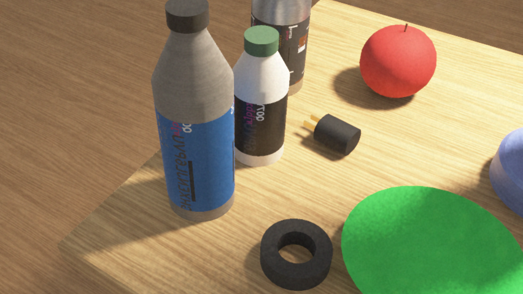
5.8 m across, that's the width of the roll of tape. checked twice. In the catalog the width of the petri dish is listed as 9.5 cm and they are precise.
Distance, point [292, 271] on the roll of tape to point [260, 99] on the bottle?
~15.2 cm
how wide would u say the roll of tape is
5.8 m can't be right. It looks like about 5.8 cm.
